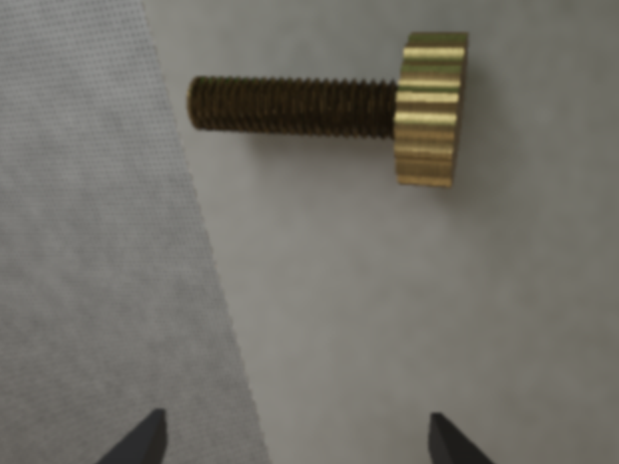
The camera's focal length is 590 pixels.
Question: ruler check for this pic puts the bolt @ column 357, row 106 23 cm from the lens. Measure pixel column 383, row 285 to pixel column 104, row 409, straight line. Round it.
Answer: It comes to 177 cm.

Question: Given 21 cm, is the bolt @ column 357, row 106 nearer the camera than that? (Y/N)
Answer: N

